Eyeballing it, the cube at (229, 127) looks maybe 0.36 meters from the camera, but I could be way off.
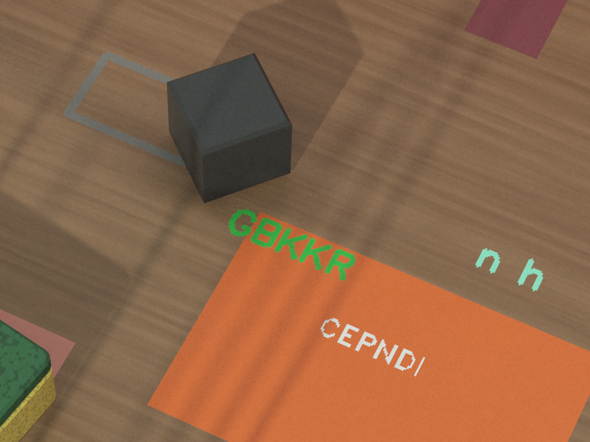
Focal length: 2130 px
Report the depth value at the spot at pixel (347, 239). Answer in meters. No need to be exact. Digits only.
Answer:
0.62
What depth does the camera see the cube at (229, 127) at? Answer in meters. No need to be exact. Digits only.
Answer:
0.61
